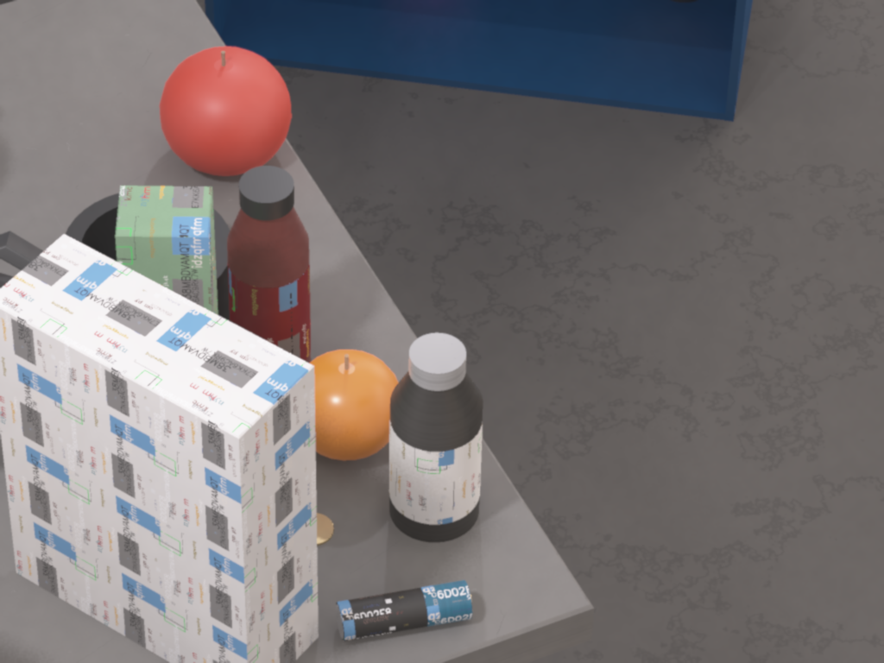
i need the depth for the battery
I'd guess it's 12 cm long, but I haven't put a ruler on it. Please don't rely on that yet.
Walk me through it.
True size ≈ 7.2 cm
Edges: (338, 621), (470, 598)
Size in pixels = √((470 - 338)² + (621 - 598)²) = 134 px
Focal length ≈ 3380 px
Distance = focal length · true size / size in pixels = 3380 · 7.2 / 134 = 181.6 cm
